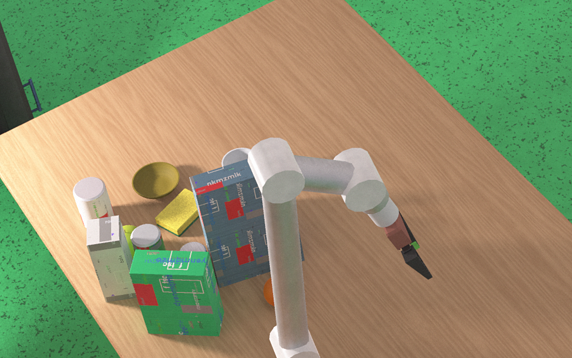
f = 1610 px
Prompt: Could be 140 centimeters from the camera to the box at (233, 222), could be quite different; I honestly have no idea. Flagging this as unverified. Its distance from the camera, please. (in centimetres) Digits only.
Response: 336

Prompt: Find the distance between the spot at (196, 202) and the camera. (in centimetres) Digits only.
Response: 334

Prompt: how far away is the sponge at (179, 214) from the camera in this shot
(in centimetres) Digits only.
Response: 362

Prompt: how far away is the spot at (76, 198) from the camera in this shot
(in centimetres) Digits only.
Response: 359

